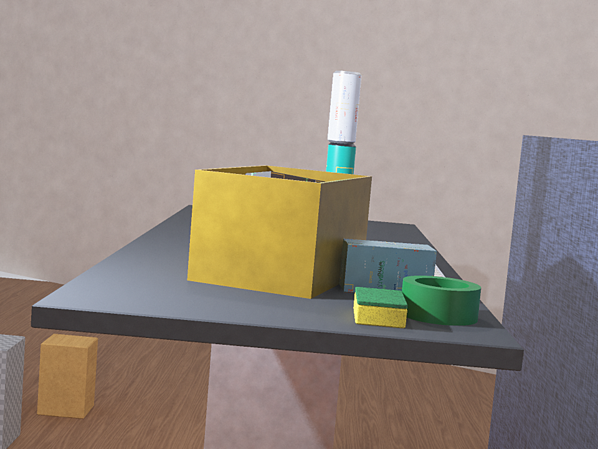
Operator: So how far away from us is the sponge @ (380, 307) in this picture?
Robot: 1.21 m.
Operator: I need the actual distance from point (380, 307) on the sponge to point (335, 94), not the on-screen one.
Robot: 0.63 m.
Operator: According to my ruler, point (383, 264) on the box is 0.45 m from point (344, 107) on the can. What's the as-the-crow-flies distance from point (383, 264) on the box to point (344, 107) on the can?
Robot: 0.45 m.
